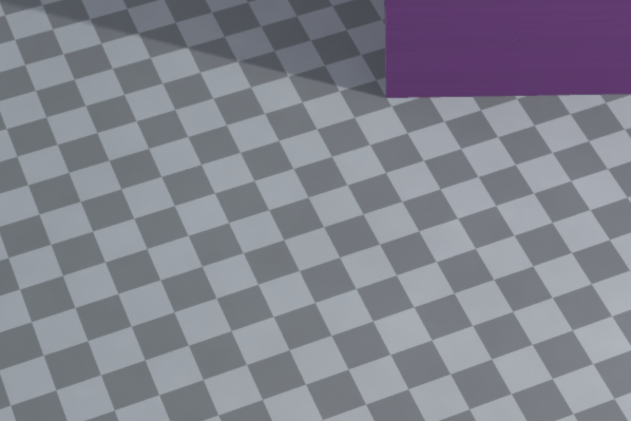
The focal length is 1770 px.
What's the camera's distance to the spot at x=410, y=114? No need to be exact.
35 inches
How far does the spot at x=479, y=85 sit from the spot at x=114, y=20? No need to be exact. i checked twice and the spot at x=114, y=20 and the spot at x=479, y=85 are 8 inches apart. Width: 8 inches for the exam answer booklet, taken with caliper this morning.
8 inches
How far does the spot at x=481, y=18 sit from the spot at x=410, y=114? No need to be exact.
3 inches
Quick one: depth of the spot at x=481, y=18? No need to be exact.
34 inches
